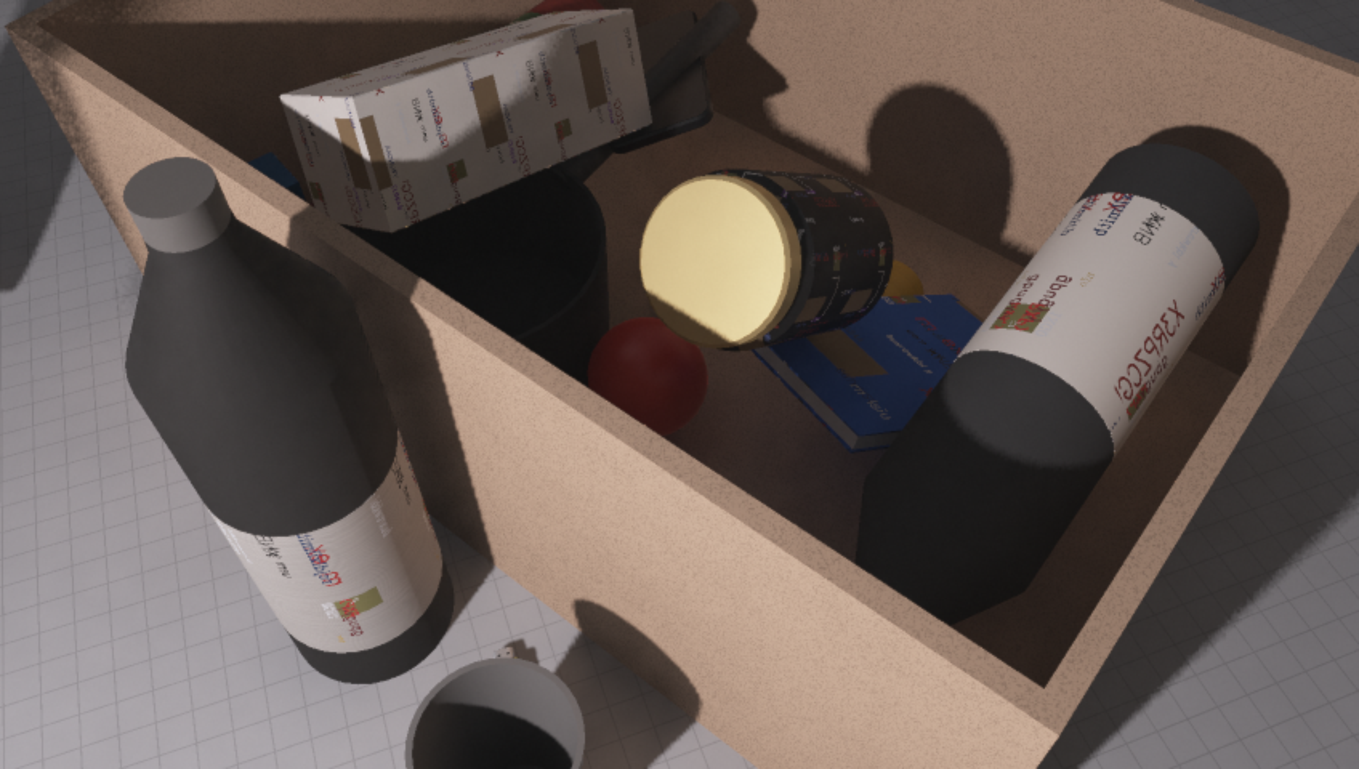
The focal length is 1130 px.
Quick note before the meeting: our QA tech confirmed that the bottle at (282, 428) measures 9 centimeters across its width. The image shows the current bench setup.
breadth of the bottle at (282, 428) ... 9 centimeters.
